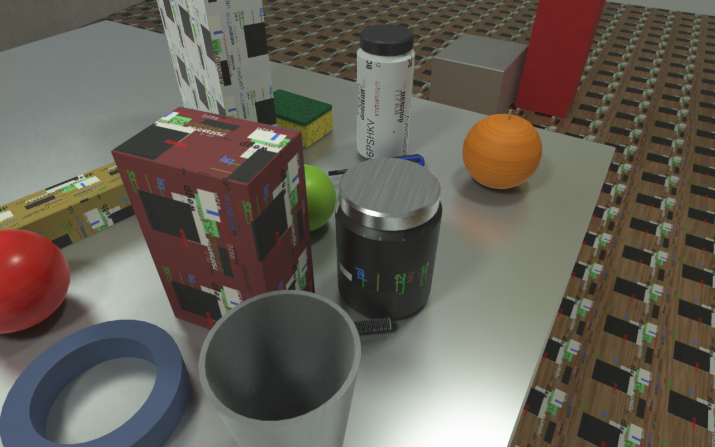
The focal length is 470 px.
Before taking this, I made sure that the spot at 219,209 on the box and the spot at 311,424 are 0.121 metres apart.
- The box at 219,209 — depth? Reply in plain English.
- 0.252 metres.
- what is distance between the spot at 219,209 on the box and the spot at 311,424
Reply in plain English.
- According to the information above, 0.121 metres.
